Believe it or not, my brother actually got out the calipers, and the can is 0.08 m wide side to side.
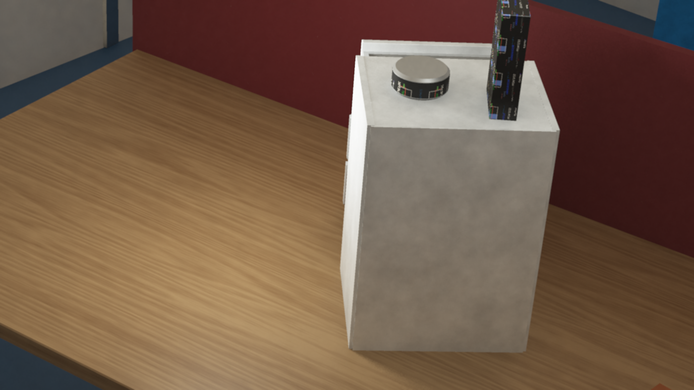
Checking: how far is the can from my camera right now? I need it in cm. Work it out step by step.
Actual size = 8.0 cm (given)
Endpoints: (391, 74), (448, 81)
Size in pixels = √((448 − 391)² + (81 − 74)²) = 57 px
Focal length ≈ 1580 px
Distance from the camera = focal length × actual size / size in pixels = 1580 × 8.0 / 57 = 221.8 cm
